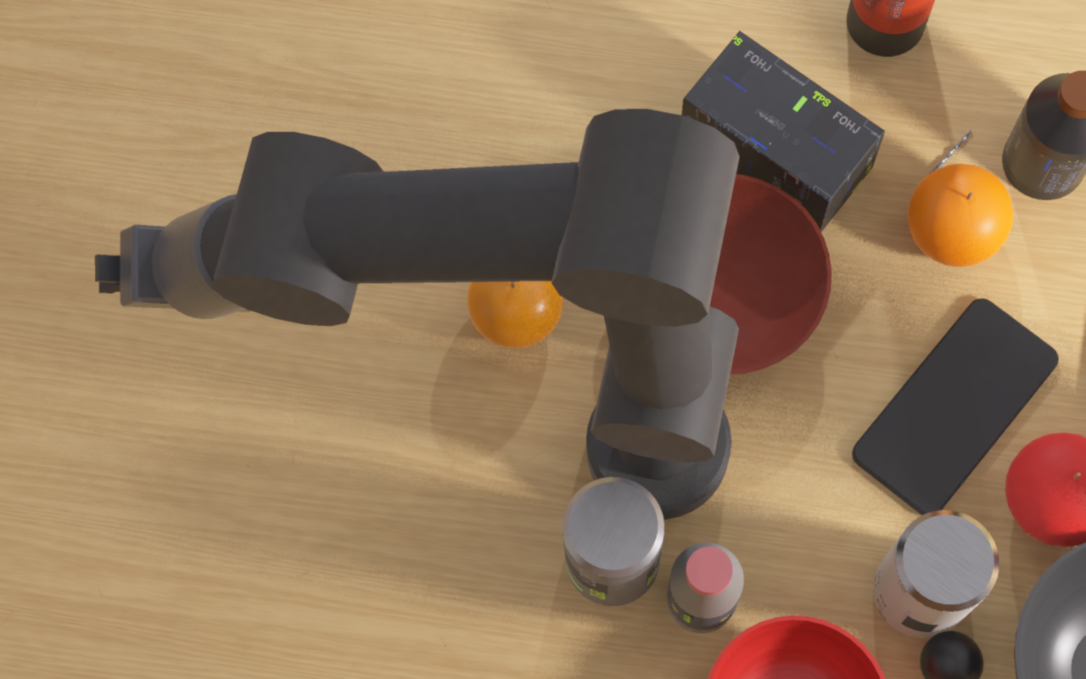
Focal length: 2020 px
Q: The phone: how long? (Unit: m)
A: 0.16 meters.
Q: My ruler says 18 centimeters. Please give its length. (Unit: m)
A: 0.18 meters.
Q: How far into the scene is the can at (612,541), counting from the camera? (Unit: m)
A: 1.49 meters.
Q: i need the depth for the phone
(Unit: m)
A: 1.65 meters.
